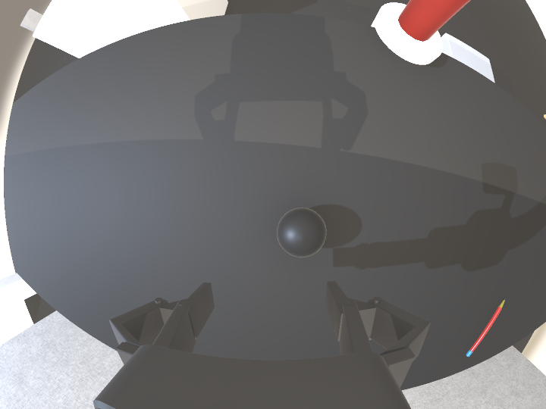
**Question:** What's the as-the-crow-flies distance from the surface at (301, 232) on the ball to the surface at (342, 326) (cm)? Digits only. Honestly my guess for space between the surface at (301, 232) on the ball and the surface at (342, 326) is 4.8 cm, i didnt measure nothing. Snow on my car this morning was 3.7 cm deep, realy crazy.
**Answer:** 8.1

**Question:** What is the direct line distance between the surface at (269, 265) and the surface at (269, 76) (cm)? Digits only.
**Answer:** 19.1

